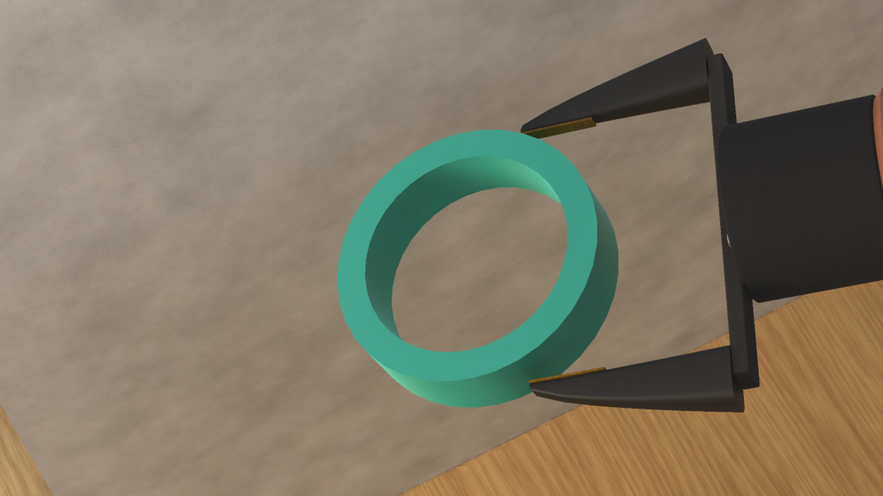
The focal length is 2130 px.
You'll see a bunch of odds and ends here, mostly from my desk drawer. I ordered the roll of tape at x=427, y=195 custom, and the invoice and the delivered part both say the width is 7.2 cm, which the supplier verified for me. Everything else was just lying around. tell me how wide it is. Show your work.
Physical size ≈ 7.2 cm (as stated)
No estimate is needed, so the answer is 7.2 cm.
